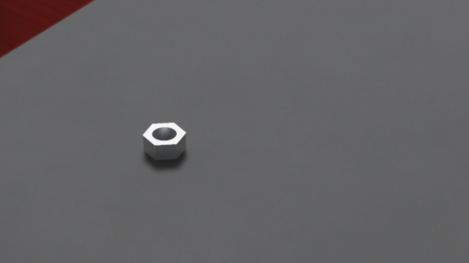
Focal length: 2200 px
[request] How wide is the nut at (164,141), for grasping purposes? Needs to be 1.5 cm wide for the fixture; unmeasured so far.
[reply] 1.1 cm
